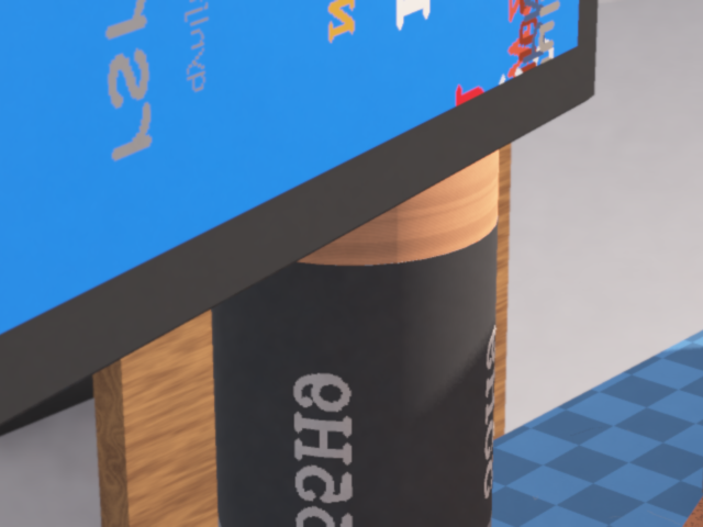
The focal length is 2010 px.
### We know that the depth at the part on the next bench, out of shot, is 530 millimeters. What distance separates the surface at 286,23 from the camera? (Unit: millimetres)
About 265 millimeters

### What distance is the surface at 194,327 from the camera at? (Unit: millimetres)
About 1654 millimeters

